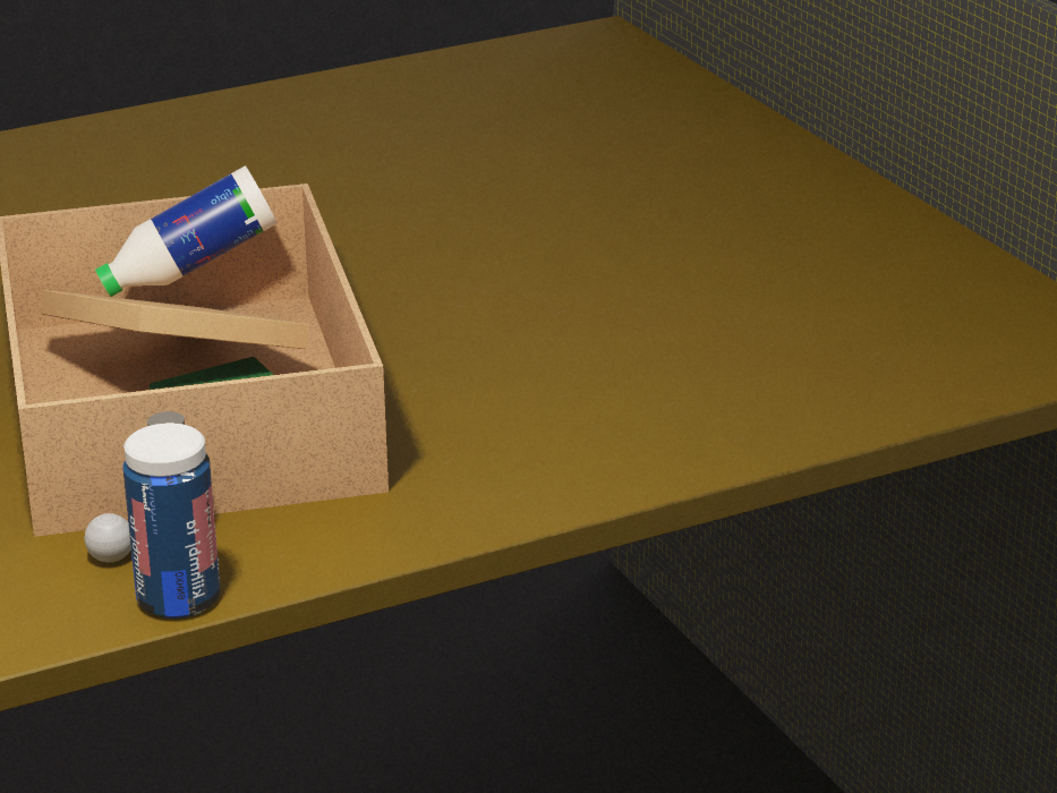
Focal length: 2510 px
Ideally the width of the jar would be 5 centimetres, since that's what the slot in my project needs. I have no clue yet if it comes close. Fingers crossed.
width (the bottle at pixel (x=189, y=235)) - 6 centimetres
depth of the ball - 202 centimetres
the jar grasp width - 6 centimetres
